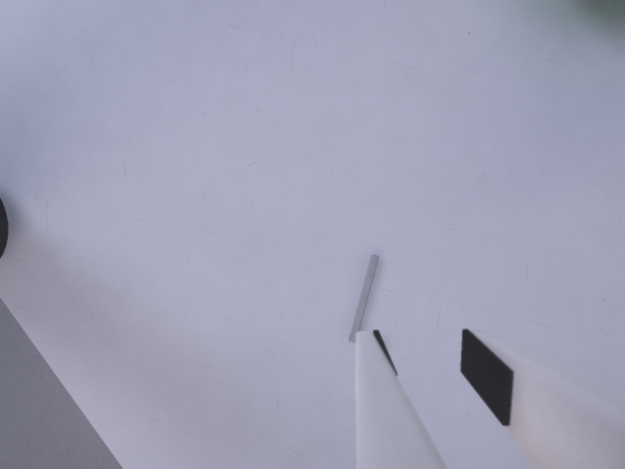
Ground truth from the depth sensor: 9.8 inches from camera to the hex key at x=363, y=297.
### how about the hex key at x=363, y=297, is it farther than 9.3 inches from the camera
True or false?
true

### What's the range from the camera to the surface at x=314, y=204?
approx. 9.7 inches

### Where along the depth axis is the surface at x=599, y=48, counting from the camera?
approx. 8.9 inches

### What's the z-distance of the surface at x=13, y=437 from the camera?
approx. 57.8 inches

